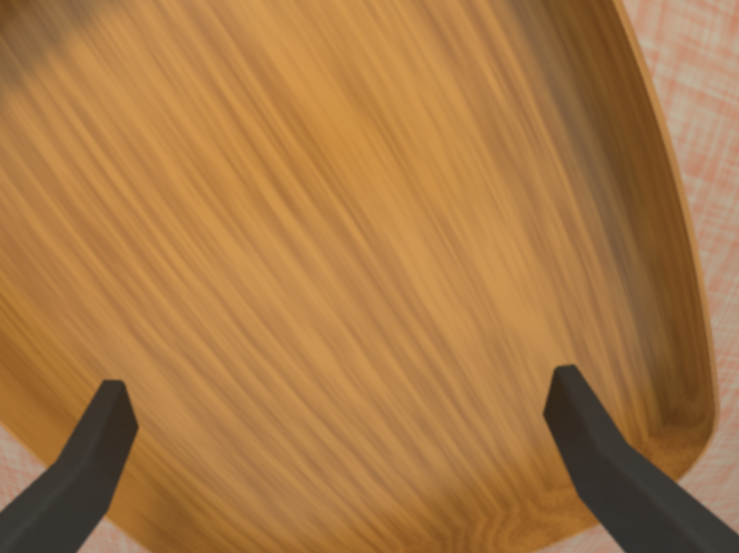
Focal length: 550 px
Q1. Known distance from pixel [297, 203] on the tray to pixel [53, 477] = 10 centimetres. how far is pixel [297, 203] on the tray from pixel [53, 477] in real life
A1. 10 centimetres

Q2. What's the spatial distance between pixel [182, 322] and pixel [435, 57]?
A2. 11.5 centimetres

